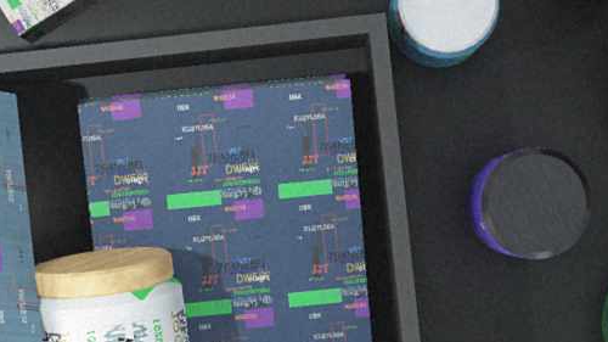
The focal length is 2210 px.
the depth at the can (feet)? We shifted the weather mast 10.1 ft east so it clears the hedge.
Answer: 4.3 ft.
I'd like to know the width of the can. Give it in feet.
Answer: 0.2 ft.
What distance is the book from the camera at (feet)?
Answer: 4.4 ft.
